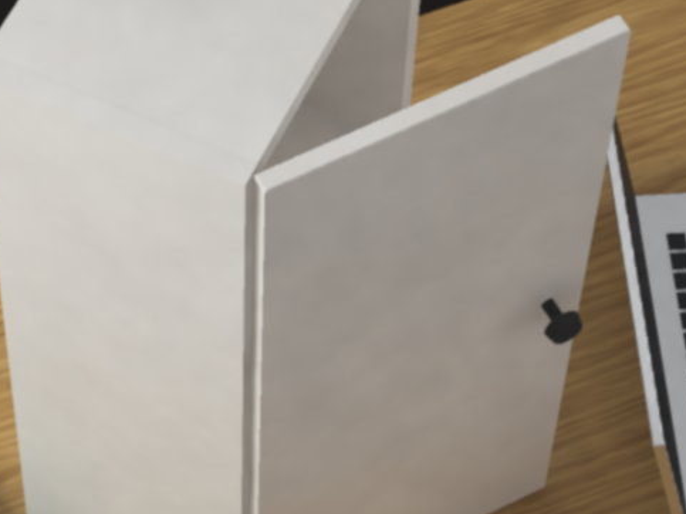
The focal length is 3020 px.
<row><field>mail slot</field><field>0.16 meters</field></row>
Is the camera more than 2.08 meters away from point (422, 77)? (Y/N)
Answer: Y
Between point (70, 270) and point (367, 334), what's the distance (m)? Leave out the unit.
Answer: 0.2
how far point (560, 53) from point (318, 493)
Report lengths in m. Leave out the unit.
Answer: 0.46
